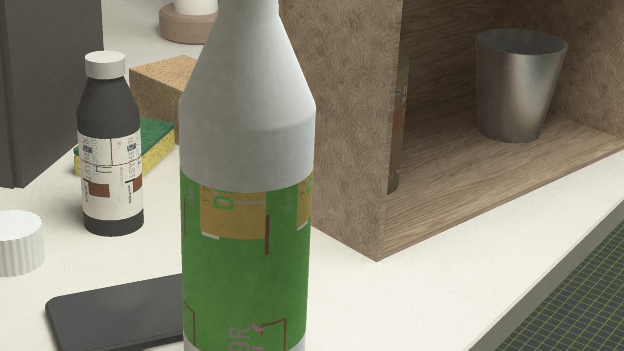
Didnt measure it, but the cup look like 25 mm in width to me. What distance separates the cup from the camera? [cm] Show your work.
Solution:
True span ≈ 7.7 cm
Endpoints: (477, 85), (555, 85)
Span in pixels = 555 - 477 = 78 px
Focal length ≈ 940 px
Distance from the camera = focal length · true span / span in pixels = 940 · 7.7 / 78 = 92.8 cm
